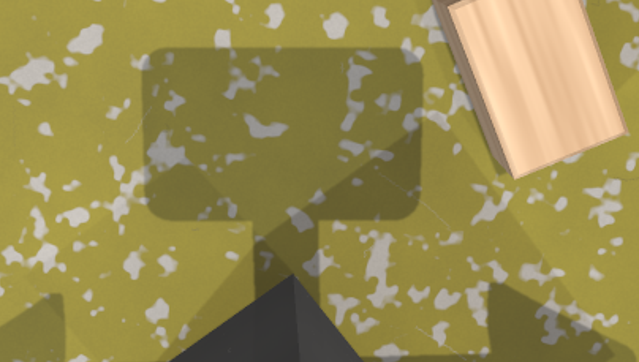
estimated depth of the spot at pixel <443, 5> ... 0.253 metres.
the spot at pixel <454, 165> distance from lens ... 0.286 metres.
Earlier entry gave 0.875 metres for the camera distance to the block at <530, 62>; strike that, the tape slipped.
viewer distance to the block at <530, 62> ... 0.25 metres.
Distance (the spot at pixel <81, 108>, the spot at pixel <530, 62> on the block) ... 0.122 metres.
